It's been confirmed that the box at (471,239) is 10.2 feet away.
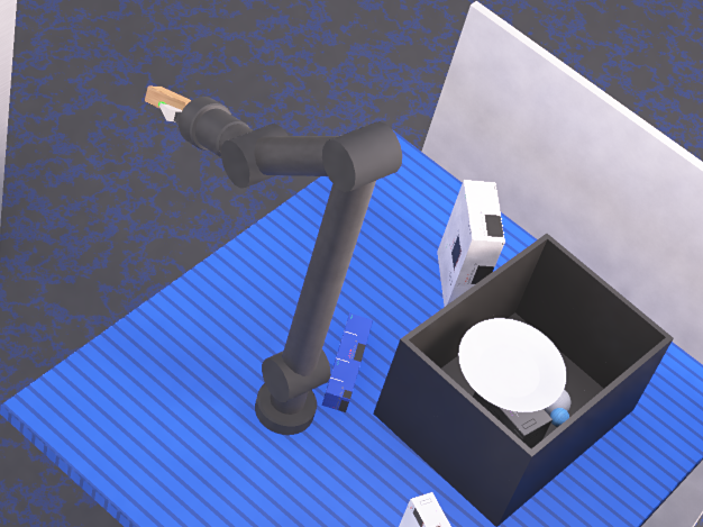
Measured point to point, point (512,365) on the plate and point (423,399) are 0.6 feet apart.
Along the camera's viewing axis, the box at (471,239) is 10.2 feet out.
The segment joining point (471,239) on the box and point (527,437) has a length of 1.2 feet.
